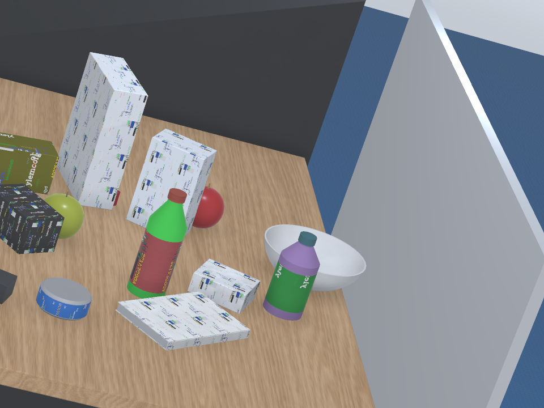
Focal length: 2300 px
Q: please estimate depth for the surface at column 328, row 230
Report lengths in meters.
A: 6.44 m.
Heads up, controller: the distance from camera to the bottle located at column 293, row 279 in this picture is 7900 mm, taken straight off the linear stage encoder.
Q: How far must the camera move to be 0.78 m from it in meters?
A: 7.12 m.
